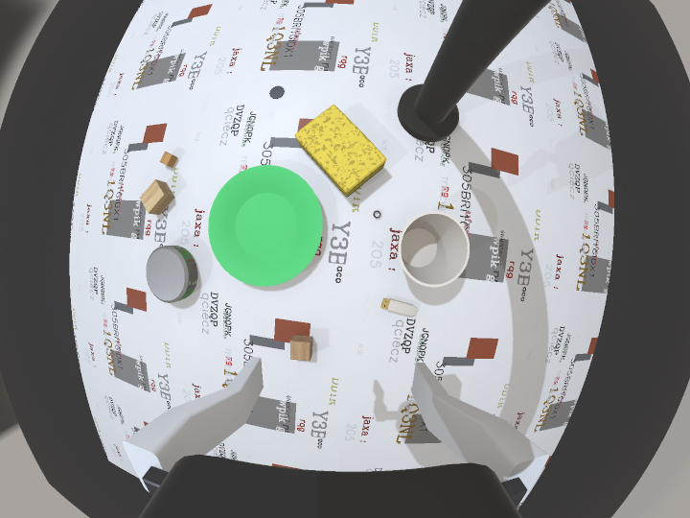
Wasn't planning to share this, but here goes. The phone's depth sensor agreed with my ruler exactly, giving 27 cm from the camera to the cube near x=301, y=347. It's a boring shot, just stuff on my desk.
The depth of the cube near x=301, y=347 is 27 cm.
